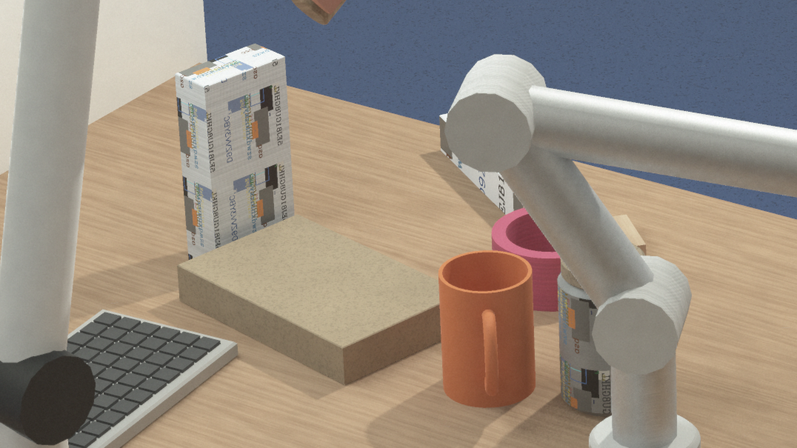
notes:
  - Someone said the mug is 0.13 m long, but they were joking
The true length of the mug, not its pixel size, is 0.12 m.
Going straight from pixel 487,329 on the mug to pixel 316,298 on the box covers 0.21 m.
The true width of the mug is 0.07 m.
